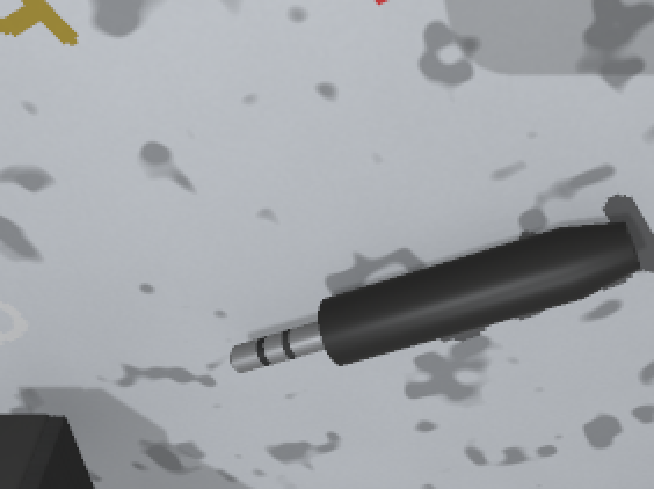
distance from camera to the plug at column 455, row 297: 0.092m.
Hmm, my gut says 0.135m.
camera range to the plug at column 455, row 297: 0.092m.
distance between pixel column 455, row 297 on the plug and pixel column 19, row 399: 0.068m.
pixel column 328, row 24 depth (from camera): 0.077m.
